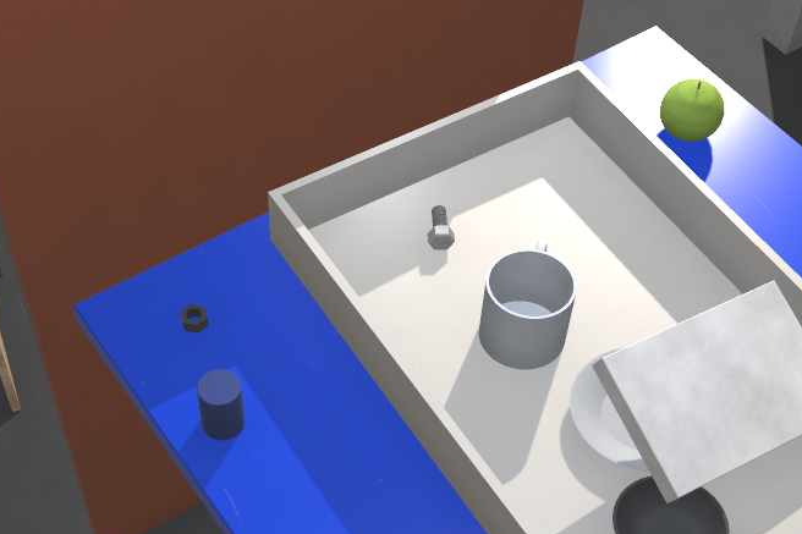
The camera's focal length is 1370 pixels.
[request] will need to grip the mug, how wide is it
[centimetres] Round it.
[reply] Roughly 9 cm
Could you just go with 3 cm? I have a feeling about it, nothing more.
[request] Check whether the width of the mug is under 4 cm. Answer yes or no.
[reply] No
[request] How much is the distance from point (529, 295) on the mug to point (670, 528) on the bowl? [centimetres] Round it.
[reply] Roughly 29 cm
